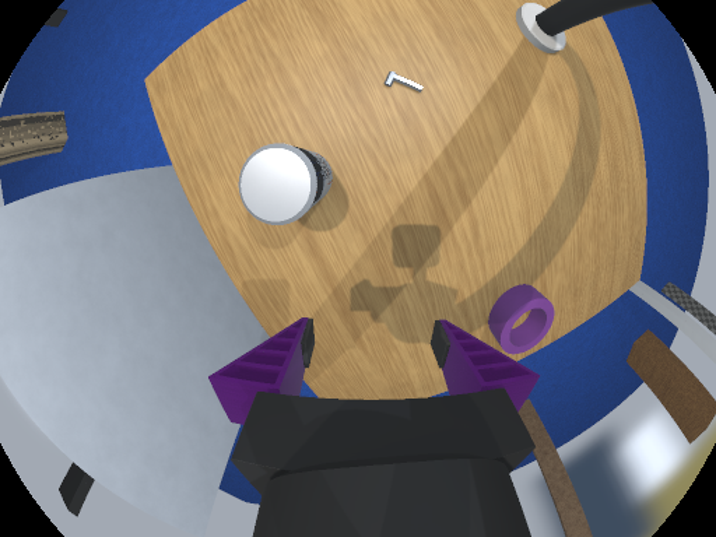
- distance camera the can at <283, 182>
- Around 17.4 cm
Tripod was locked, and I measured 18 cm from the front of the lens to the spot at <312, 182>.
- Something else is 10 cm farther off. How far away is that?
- 28 cm
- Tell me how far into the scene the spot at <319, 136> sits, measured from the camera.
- Around 27.3 cm
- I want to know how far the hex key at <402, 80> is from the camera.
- Around 23.5 cm
